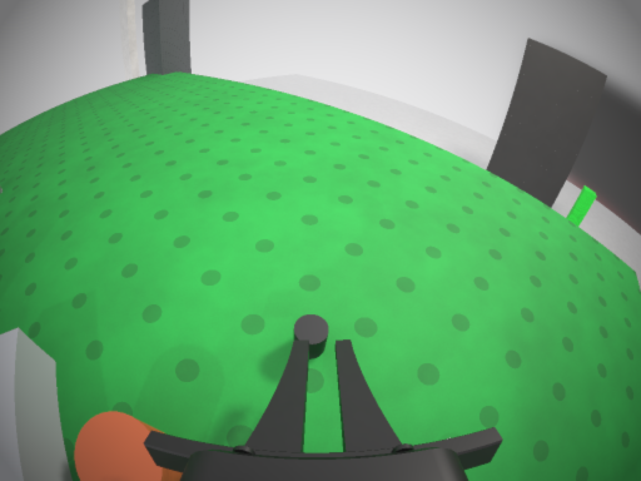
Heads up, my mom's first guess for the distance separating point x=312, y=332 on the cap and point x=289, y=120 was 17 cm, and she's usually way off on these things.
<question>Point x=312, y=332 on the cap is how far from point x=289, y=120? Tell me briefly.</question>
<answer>35.1 cm or so.</answer>
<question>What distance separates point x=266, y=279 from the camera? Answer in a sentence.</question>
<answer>Point x=266, y=279 sits about 17.2 cm away.</answer>
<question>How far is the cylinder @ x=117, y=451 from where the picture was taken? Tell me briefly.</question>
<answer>Depth: 6.2 cm.</answer>
